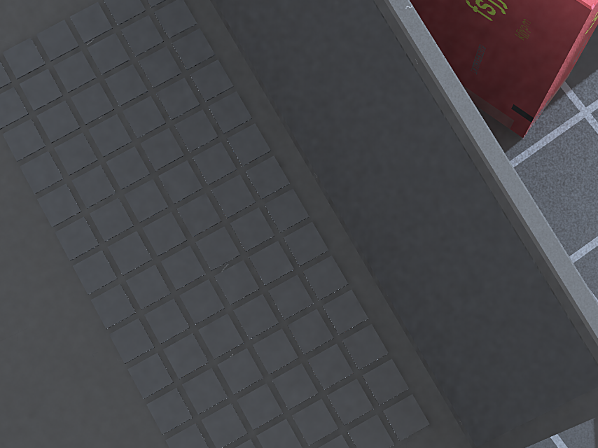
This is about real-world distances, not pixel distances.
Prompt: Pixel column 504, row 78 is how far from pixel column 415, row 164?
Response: 120 mm

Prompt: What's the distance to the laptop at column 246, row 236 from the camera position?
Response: 630 mm

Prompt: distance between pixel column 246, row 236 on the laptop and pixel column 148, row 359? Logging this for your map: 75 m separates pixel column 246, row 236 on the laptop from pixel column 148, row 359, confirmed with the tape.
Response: About 75 mm, going by the photo. Is 75 m a typo?

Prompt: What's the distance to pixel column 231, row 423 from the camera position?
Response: 611 mm

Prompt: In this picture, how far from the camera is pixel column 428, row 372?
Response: 615 mm

